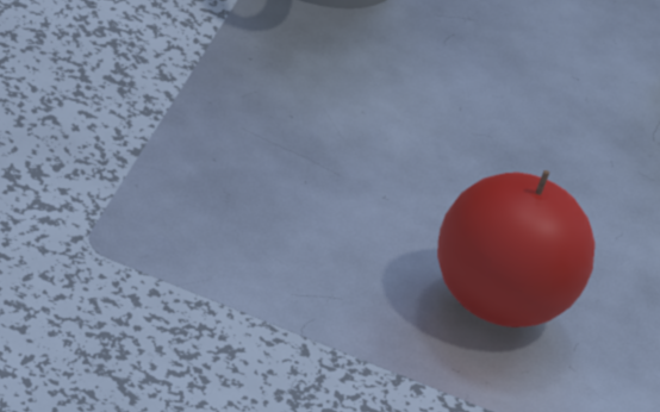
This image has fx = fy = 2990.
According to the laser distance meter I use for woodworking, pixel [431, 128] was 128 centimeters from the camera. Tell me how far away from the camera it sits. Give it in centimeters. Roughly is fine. In camera coordinates, pixel [431, 128] has a depth of 128 centimeters.
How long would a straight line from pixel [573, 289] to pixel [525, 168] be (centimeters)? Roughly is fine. The direct distance between pixel [573, 289] and pixel [525, 168] works out to 13 centimeters.
